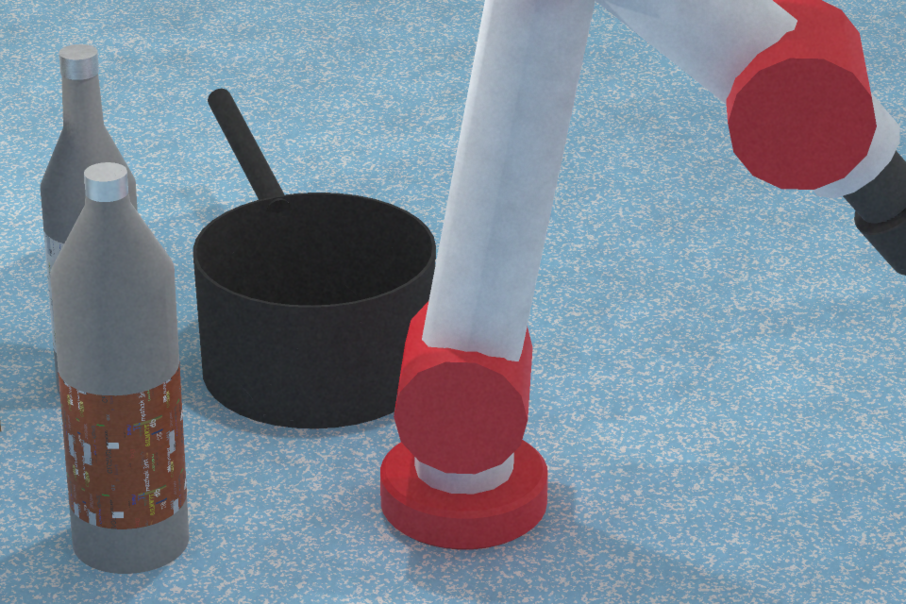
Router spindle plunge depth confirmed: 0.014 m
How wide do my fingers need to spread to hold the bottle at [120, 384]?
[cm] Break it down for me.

Depth ≈ 183.9 cm
Endpoints: (58, 372), (179, 363)
Apparent size = √((179 - 58)² + (372 - 363)²) = 121 px
Focal length ≈ 2560 px
Real size = depth × apparent size / focal length = 183.9 × 121 / 2560 = 8.7 cm
